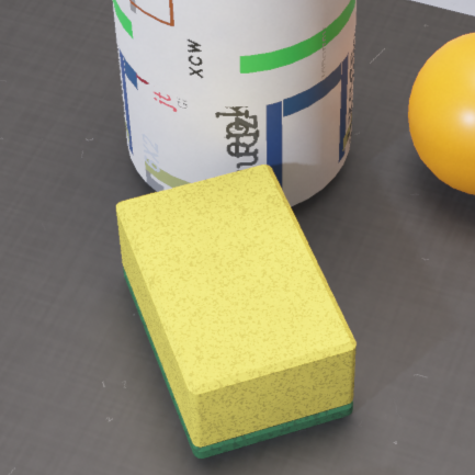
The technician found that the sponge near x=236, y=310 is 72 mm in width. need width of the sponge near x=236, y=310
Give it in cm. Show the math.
Real size = 7.2 cm (your figure)
There's nothing to calculate: the width is 7.2 cm.
